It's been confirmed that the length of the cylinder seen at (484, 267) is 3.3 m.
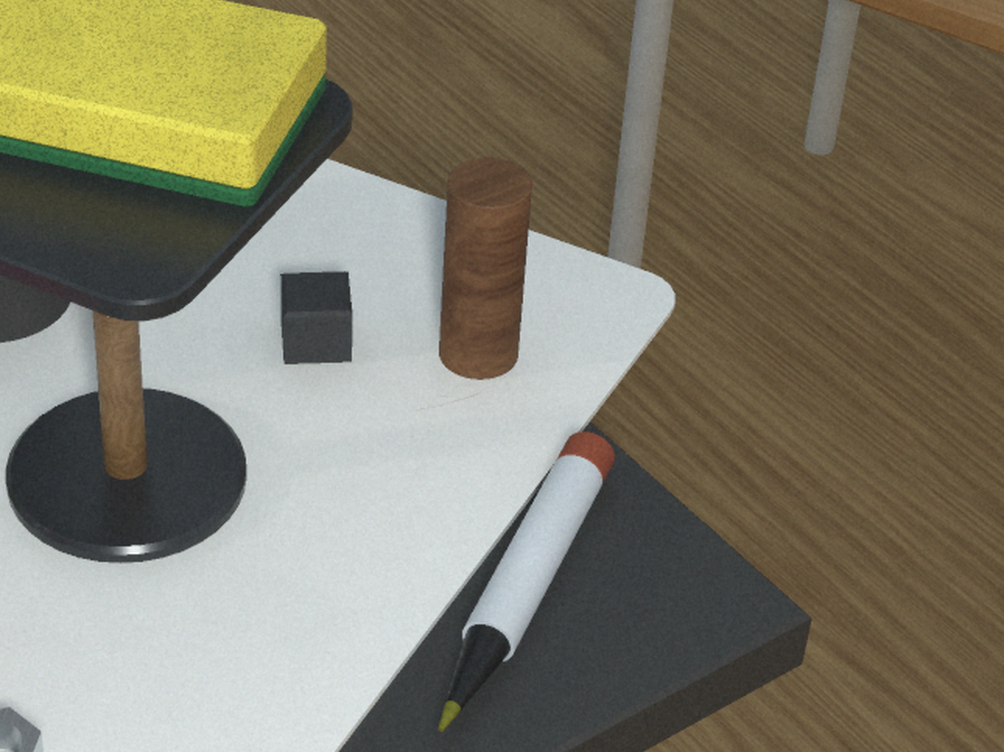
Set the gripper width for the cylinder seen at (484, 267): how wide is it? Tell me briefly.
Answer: Approximately 1.1 inches.
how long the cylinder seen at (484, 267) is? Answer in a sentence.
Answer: I think there's been a mix-up: it looks like 3.3 inches, not 3.3 m.
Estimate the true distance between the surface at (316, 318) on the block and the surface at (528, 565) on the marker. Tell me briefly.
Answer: About 5.4 inches apart.
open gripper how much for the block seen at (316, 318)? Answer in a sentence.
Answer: It measures about 1 inch.
